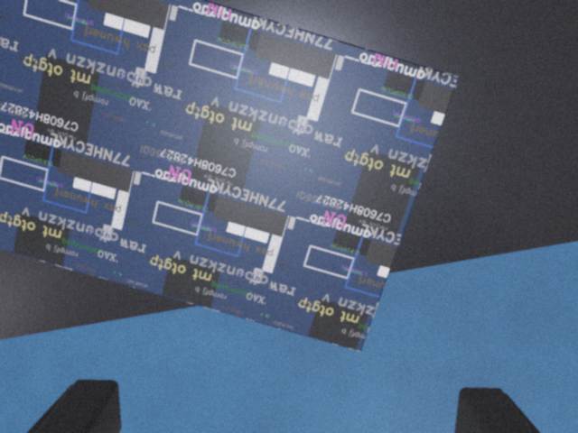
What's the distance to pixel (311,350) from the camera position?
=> 10 inches
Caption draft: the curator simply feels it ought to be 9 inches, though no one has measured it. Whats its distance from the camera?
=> 10 inches
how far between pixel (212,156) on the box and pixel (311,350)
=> 5 inches
